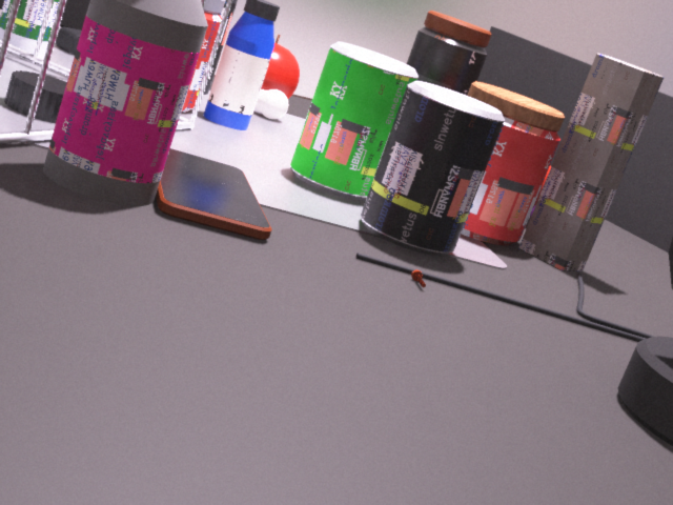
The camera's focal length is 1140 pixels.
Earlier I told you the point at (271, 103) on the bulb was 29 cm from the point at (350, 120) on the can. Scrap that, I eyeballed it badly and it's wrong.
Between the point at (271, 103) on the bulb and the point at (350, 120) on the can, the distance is 25 cm.
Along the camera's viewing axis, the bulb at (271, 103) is 112 cm out.
